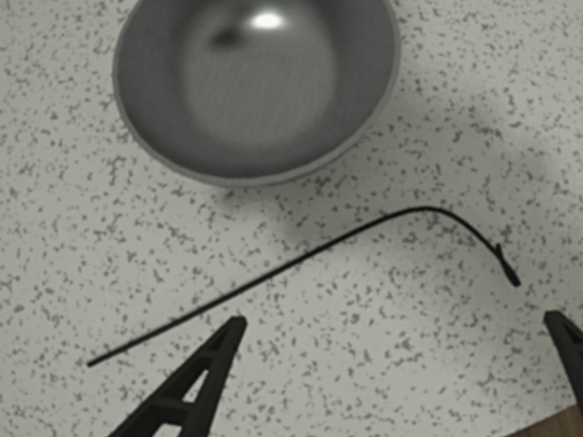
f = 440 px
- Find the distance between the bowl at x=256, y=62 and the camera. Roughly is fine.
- 10 in.
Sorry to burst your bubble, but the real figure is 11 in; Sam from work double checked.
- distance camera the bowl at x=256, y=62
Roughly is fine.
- 11 in.
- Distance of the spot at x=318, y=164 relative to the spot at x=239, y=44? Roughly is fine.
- 5 in.
